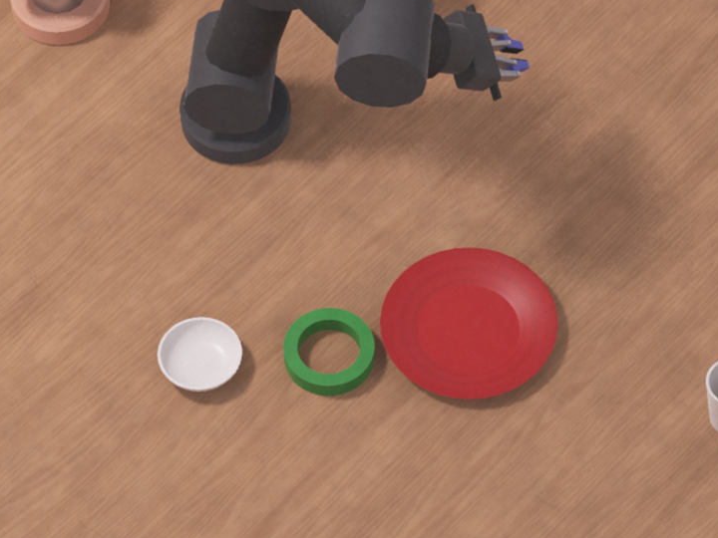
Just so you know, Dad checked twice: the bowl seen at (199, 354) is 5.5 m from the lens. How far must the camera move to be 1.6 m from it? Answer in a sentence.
That would be 3.9 m.
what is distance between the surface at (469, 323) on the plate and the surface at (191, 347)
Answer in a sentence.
The surface at (469, 323) on the plate and the surface at (191, 347) are 0.4 m apart.
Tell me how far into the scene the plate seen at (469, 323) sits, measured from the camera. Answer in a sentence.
The z-distance from the camera to the plate seen at (469, 323) is 5.5 m.
